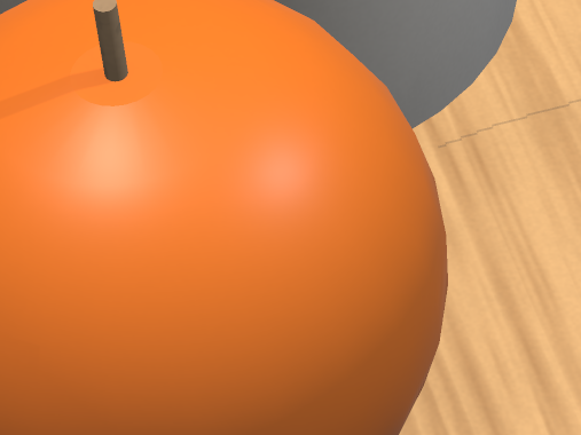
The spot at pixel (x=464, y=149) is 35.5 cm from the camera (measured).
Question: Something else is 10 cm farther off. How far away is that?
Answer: 45.5 cm

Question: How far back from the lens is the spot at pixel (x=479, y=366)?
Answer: 32.9 cm

